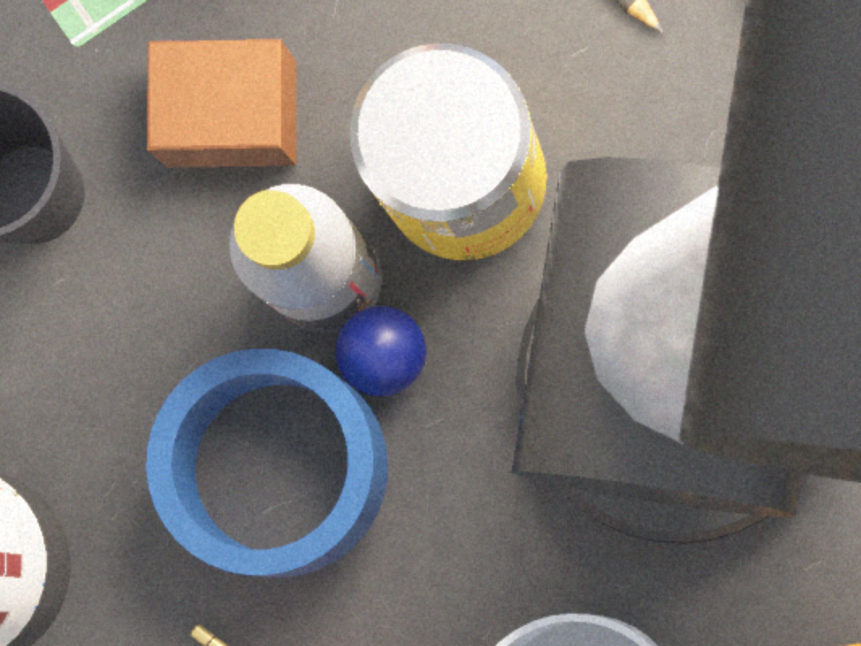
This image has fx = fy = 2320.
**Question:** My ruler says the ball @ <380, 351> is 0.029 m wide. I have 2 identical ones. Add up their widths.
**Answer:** 0.058 m

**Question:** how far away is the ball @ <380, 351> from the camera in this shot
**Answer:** approximately 0.759 m

